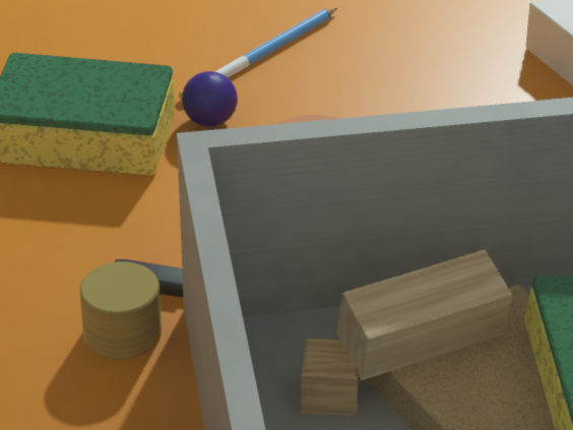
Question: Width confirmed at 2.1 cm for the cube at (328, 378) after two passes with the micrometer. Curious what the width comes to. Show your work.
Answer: Physical size = 2.1 cm (your figure)
There's nothing to calculate: the width is 2.1 cm.
